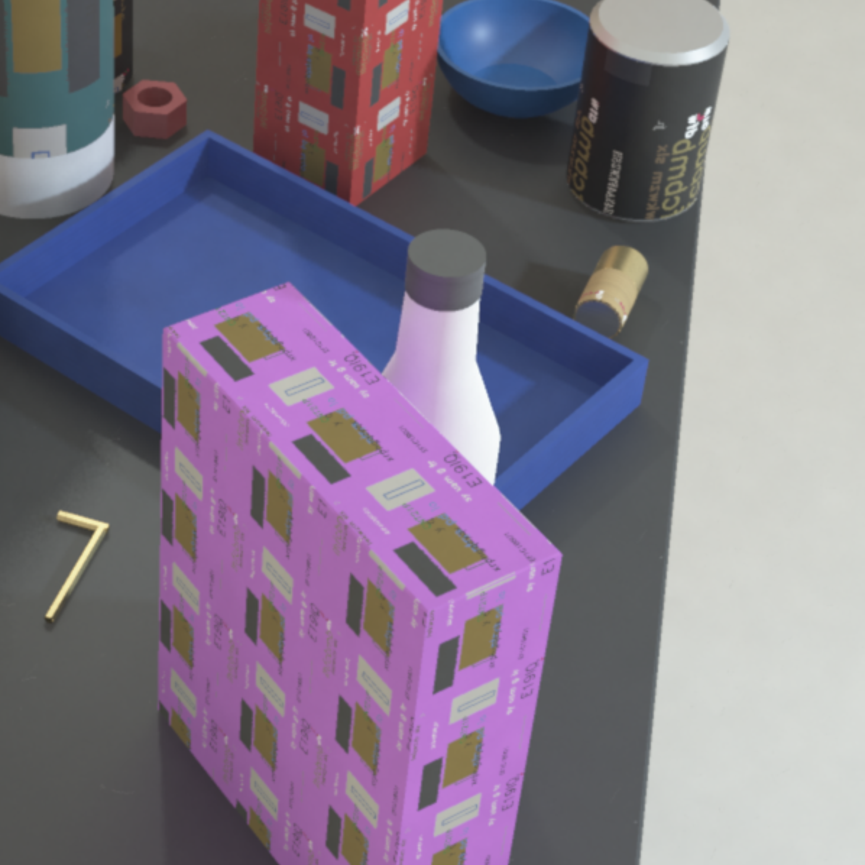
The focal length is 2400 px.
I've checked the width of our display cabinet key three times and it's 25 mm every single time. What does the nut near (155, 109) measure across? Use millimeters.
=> Something like 35 mm.
